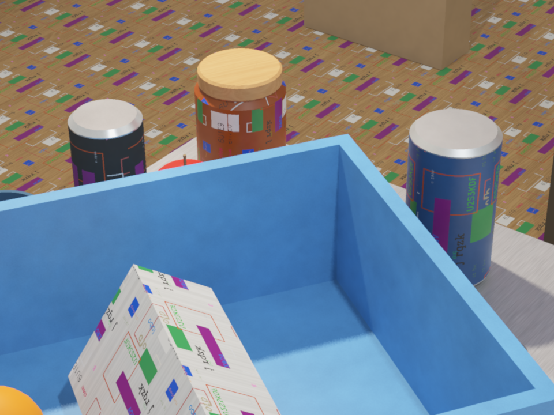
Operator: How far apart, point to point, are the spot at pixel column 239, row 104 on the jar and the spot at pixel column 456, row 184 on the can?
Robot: approximately 21.7 centimeters
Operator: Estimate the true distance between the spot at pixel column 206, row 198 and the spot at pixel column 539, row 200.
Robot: approximately 191.9 centimeters
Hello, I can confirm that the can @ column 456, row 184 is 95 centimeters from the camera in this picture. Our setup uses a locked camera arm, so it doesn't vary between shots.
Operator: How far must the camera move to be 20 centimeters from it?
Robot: 75 centimeters
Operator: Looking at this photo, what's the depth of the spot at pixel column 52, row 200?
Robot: approximately 89.2 centimeters
